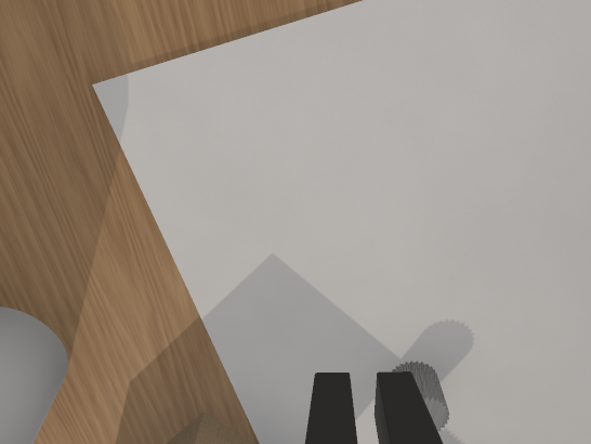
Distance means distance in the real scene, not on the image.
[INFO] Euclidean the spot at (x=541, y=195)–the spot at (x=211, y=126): 13.1 centimeters.
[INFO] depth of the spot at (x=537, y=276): 20.3 centimeters.
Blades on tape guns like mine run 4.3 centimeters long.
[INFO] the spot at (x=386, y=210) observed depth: 19.3 centimeters.
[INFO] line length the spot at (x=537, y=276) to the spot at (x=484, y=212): 4 centimeters.
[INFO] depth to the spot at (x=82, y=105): 18.3 centimeters.
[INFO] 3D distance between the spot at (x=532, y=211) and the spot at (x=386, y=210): 5.8 centimeters.
